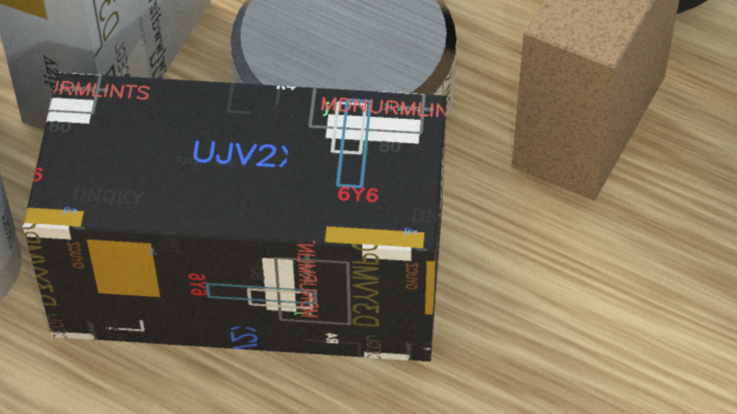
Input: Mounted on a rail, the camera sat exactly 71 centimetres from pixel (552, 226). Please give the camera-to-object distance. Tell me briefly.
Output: It's 71 centimetres.
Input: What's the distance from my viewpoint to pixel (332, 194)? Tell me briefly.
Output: Depth: 63.3 centimetres.
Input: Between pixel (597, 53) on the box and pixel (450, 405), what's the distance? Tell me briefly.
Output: 13.1 centimetres
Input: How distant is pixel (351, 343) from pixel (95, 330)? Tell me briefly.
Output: Straight line: 9 centimetres.
